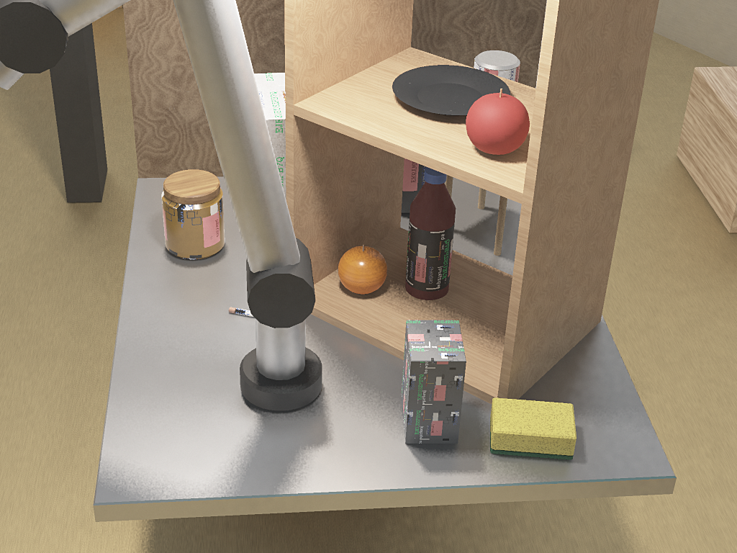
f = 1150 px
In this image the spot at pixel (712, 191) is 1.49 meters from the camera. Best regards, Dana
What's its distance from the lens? 1.49 meters
